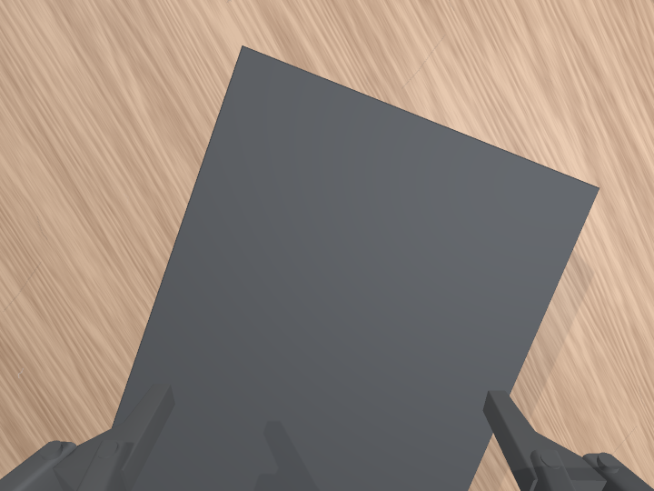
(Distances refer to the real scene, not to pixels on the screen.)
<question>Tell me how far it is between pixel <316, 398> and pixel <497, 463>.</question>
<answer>~158 mm</answer>
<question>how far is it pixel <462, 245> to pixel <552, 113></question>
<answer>~126 mm</answer>
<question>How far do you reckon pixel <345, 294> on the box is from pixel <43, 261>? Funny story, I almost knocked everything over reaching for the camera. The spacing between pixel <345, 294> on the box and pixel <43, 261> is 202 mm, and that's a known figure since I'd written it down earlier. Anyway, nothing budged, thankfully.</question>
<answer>202 mm</answer>
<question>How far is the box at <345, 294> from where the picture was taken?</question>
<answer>~167 mm</answer>
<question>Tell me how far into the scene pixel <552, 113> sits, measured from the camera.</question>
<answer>~223 mm</answer>
